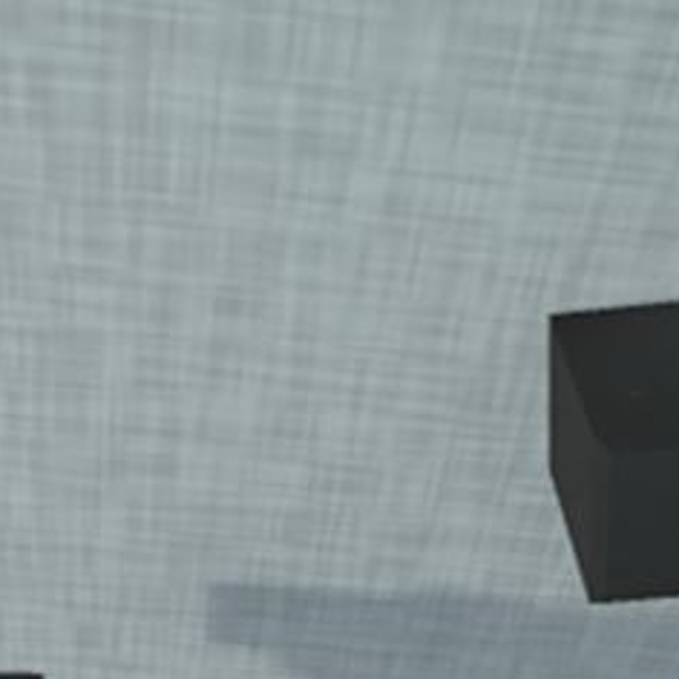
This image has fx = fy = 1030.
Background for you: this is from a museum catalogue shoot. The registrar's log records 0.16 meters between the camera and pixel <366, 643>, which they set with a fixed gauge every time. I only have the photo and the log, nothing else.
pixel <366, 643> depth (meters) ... 0.16
